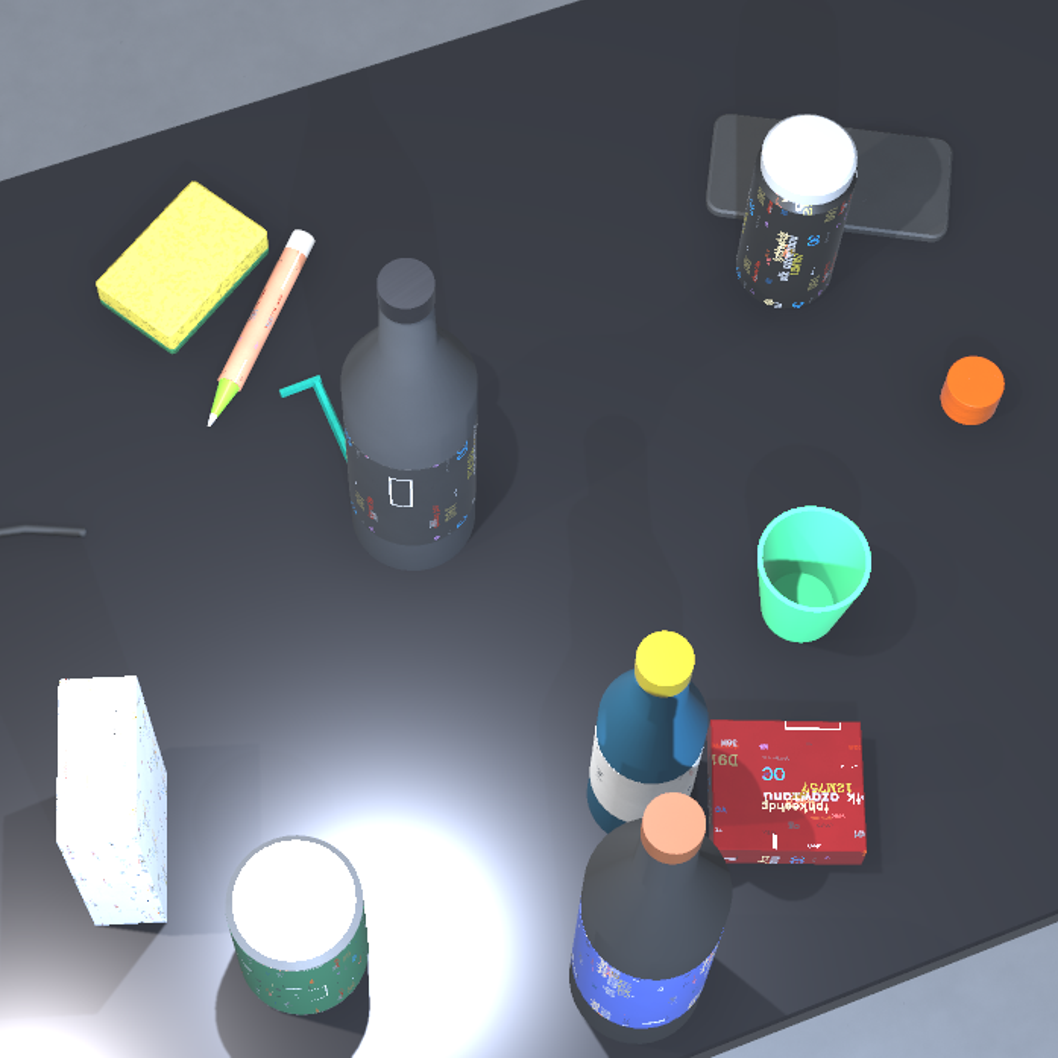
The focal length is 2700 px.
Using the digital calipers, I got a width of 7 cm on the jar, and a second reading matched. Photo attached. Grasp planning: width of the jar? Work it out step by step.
Actual span ≈ 7.0 cm (from the question)
So the width is 7.0 cm.
